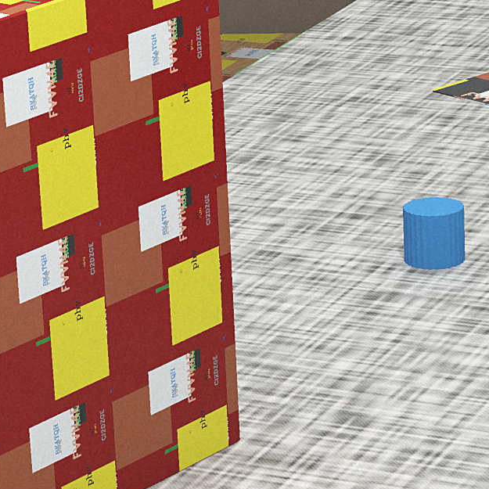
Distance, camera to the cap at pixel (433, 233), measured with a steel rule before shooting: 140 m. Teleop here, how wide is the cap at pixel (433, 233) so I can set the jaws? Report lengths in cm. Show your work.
140 m can't be right, so I'll go by the picture.
Distance from the camera ≈ 129.5 cm
Edges: (404, 233), (464, 233)
Apparent size = 464 - 404 = 60 px
Focal length ≈ 2820 px
Real size = distance from the camera × apparent size / focal length = 129.5 × 60 / 2820 = 2.8 cm
